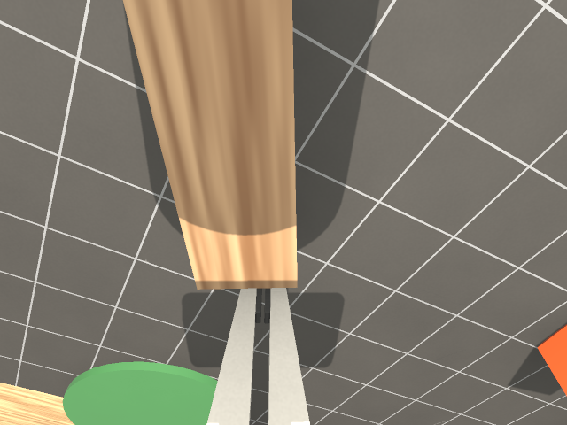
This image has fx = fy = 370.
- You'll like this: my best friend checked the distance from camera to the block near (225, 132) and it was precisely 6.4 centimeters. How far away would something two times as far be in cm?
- 12.8 centimeters
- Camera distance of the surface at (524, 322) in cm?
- around 13.3 centimeters
